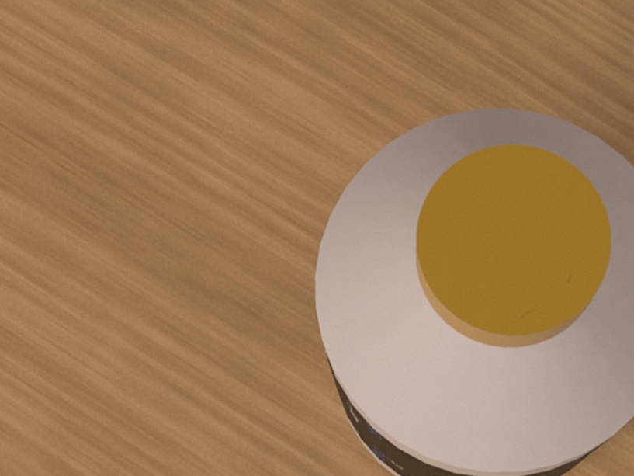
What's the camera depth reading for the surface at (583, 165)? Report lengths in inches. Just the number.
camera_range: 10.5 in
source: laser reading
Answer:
10.5
